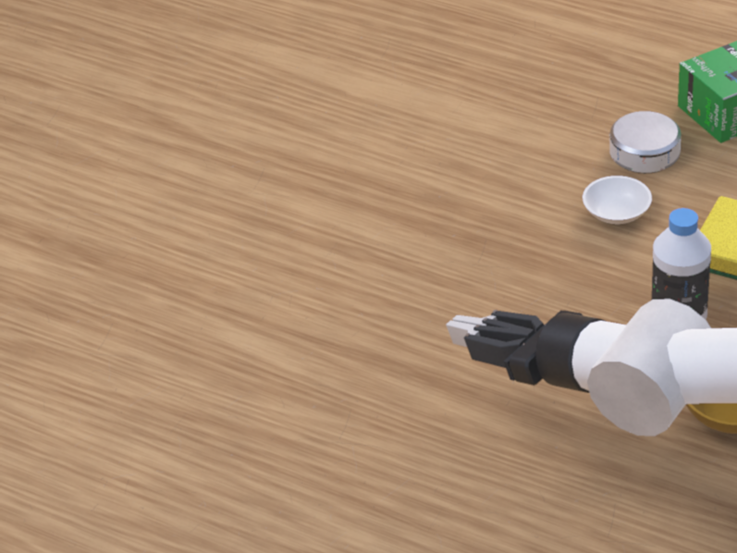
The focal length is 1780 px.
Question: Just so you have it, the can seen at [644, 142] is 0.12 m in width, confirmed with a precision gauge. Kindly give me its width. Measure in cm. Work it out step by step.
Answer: Physical size = 12.0 cm, as given
There's nothing to calculate: the width is 12.0 cm.
